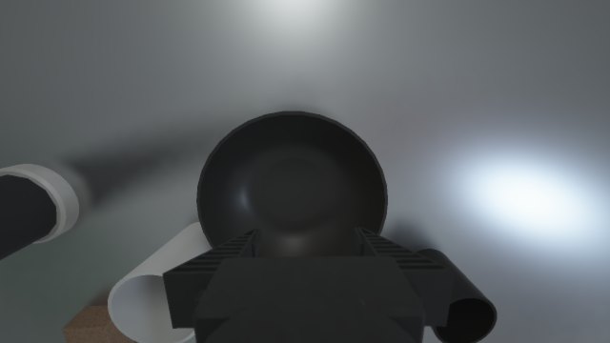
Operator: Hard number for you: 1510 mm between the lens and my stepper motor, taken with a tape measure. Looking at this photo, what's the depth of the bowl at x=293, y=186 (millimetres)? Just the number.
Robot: 285
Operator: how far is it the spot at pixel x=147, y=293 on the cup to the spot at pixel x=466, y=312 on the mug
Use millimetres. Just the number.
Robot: 346
